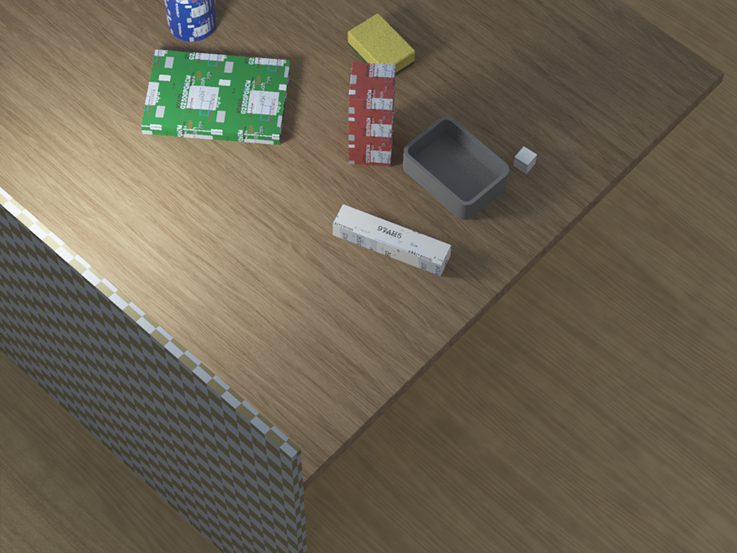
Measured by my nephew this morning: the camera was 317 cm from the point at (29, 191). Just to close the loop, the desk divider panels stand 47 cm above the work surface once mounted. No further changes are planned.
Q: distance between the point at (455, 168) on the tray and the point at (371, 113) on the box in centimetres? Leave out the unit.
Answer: 22
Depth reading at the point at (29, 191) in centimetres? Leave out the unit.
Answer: 317
